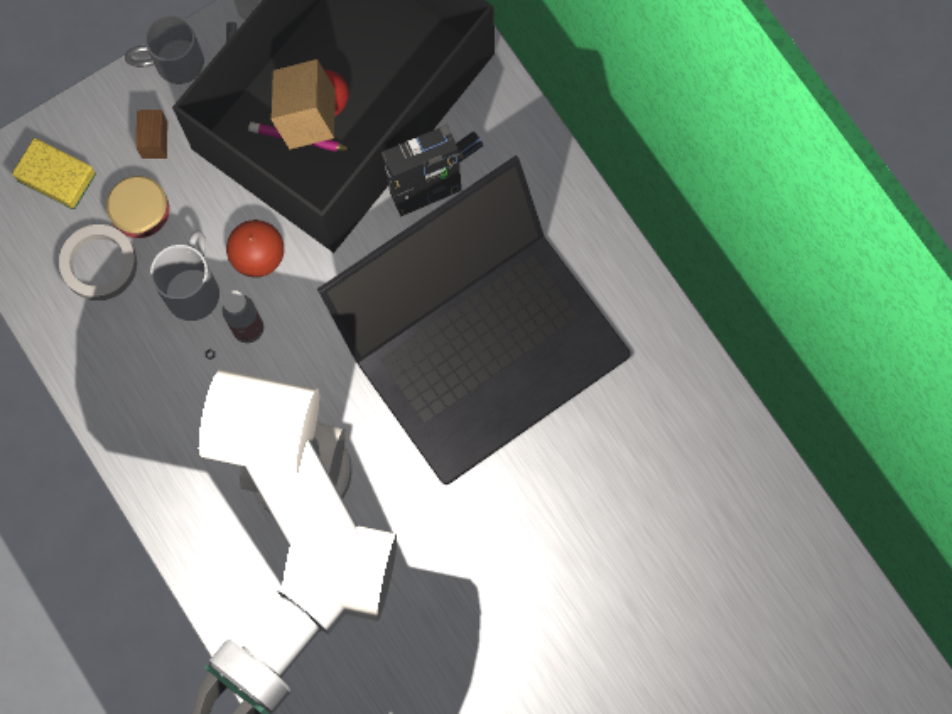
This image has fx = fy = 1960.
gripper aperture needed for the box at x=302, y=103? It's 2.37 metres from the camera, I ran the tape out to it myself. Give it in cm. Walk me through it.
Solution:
Depth ≈ 237.0 cm (given)
Opposite edges: (272, 103), (333, 103)
Span in pixels = 333 − 272 = 61 px
Real span = depth × span in pixels ÷ focal length = 237.0 × 61 ÷ 1960 = 7.4 cm
